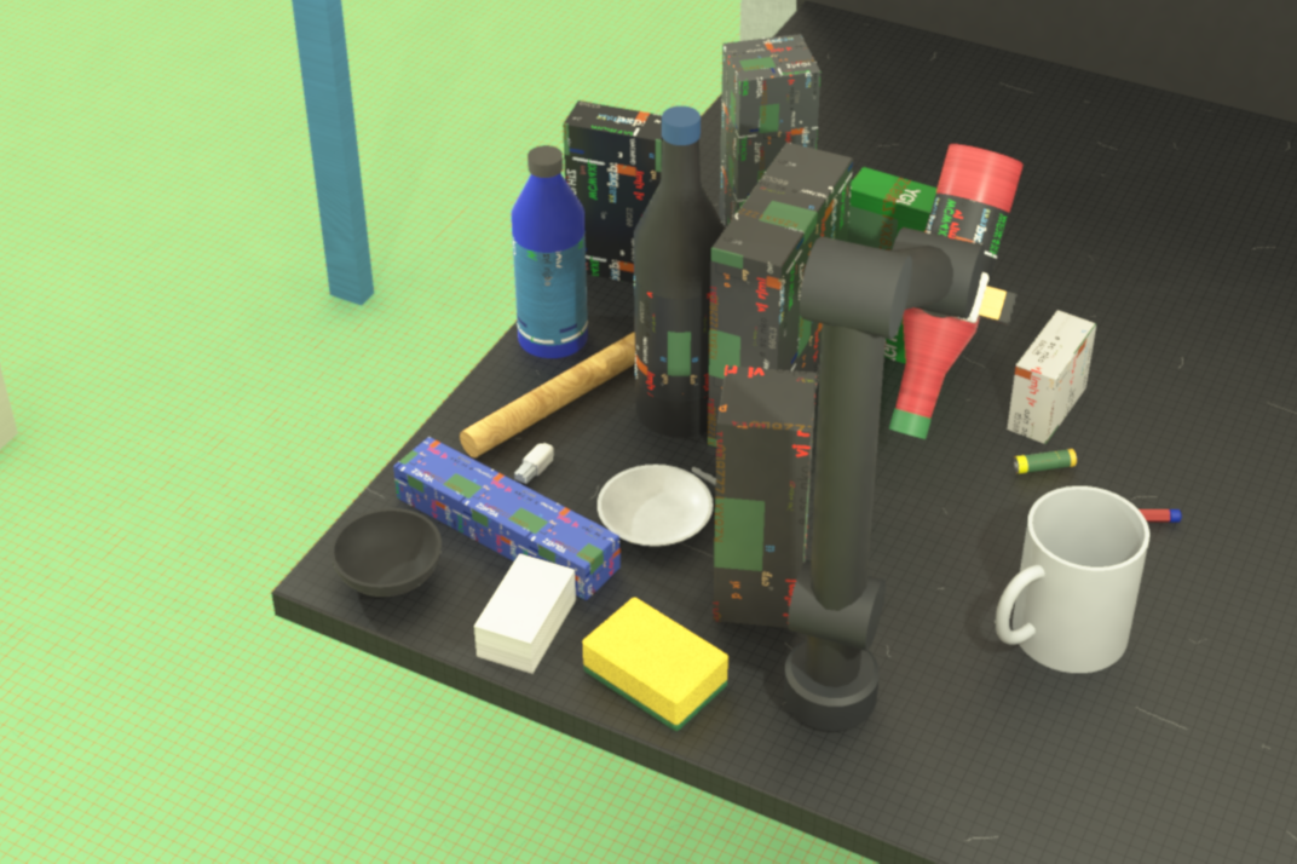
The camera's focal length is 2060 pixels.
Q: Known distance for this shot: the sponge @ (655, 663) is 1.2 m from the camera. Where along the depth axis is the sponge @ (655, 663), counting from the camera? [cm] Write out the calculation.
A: Distance = 120.0 cm (from the question)
So the depth is 120.0 cm.
